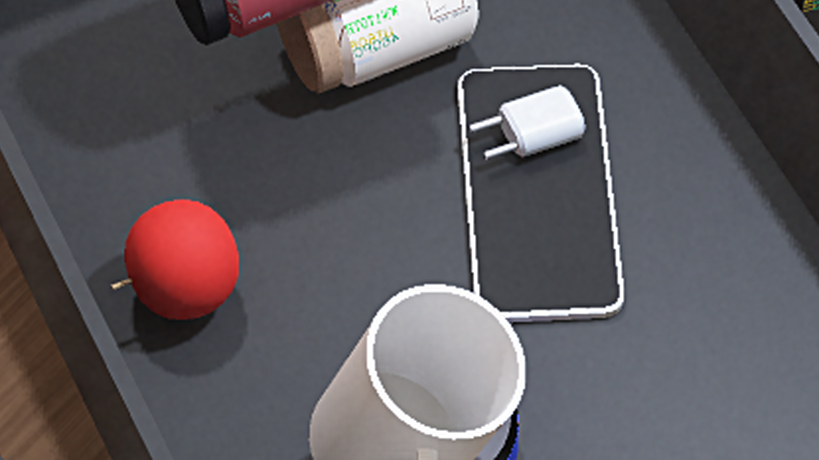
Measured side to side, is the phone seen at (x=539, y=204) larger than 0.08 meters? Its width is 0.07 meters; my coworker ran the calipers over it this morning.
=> no
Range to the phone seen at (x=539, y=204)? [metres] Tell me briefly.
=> In camera coordinates, the phone seen at (x=539, y=204) has a depth of 1.46 meters.
